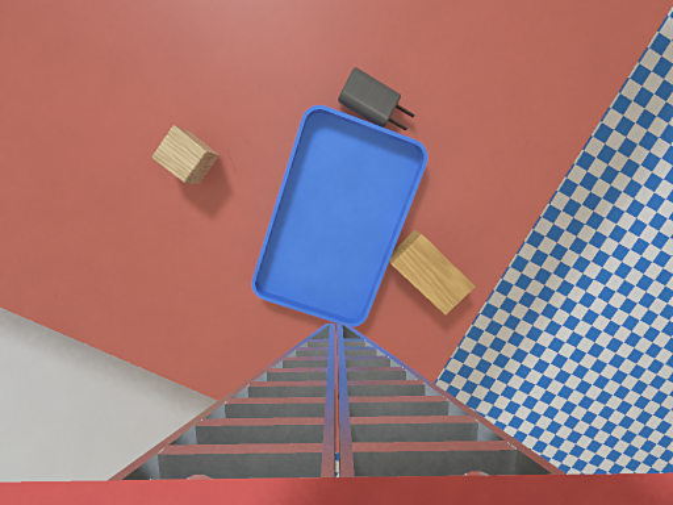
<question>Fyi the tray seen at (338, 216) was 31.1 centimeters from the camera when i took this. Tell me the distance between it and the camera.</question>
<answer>31.1 centimeters.</answer>
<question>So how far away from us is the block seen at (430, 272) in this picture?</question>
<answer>30 centimeters.</answer>
